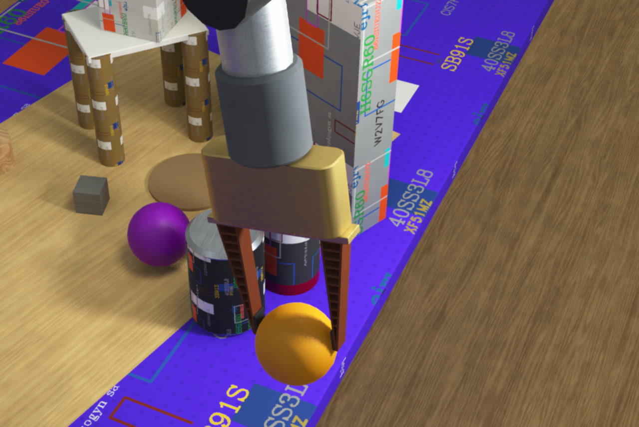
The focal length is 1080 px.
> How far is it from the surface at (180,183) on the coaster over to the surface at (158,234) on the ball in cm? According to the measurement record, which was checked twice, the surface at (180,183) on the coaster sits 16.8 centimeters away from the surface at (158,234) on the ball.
16.8 centimeters
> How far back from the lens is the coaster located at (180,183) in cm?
About 135.4 centimeters
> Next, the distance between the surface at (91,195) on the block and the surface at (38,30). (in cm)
About 44.5 centimeters
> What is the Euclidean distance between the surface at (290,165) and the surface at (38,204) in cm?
About 59.2 centimeters
